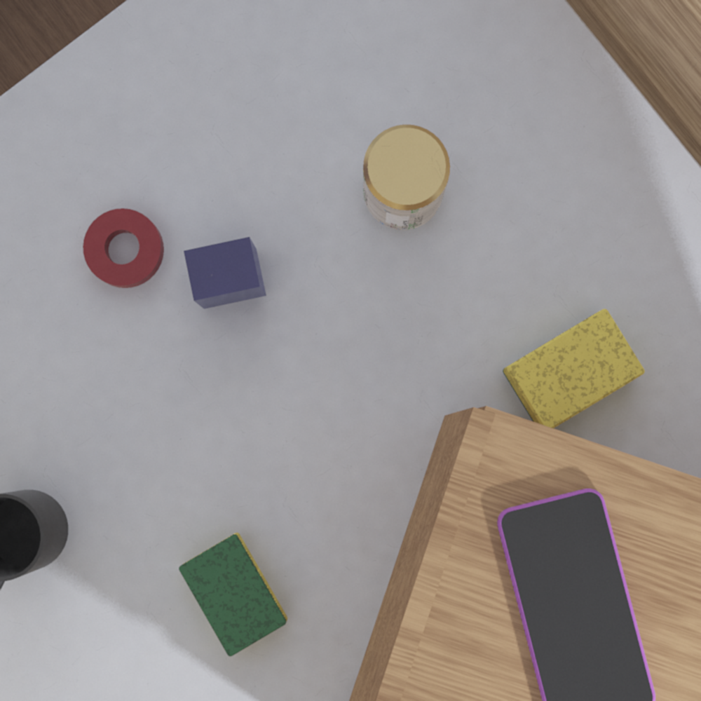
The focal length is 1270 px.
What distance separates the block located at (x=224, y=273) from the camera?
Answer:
111cm.
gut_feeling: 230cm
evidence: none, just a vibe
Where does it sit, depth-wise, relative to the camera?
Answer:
111cm.
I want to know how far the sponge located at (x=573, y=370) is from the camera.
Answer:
113cm.
